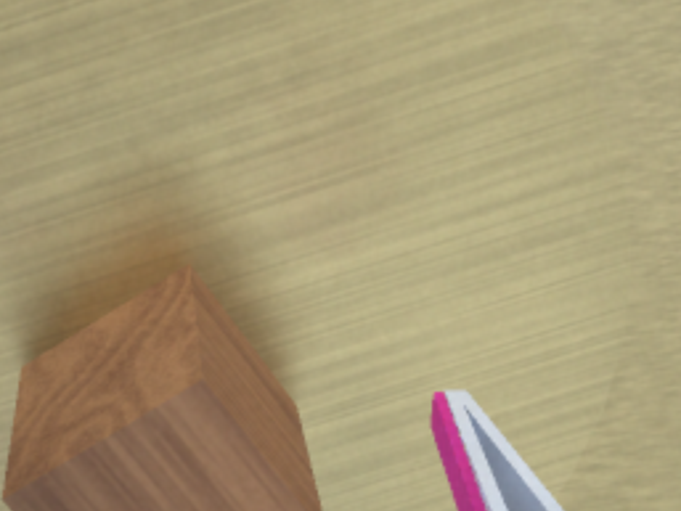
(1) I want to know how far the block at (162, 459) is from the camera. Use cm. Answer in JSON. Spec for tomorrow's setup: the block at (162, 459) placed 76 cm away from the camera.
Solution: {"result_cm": 14.6}
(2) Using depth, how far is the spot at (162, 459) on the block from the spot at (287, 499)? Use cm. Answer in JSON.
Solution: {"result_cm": 1.7}
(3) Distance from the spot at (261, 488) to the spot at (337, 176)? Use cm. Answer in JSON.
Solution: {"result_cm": 4.4}
